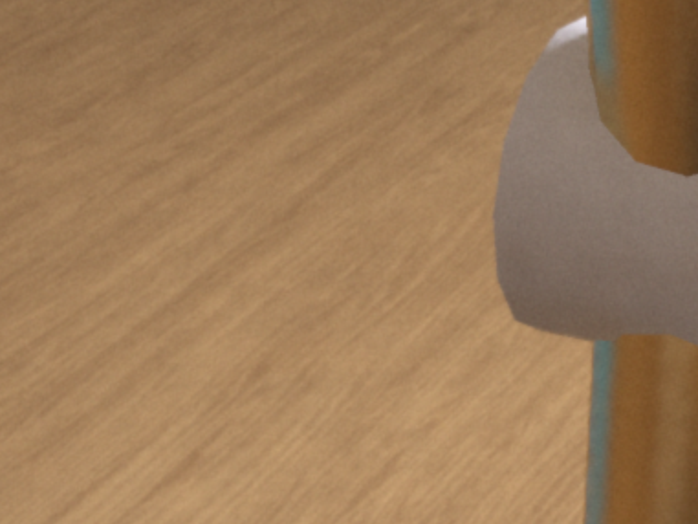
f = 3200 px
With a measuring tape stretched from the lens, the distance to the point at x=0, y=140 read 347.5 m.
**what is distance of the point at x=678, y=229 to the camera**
roughly 65.5 centimetres

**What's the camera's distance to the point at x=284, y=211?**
roughly 327 centimetres

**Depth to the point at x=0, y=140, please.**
Roughly 347.5 centimetres. The 347.5 m figure must have the wrong number or unit.

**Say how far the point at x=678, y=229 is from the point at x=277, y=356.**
roughly 223.3 centimetres

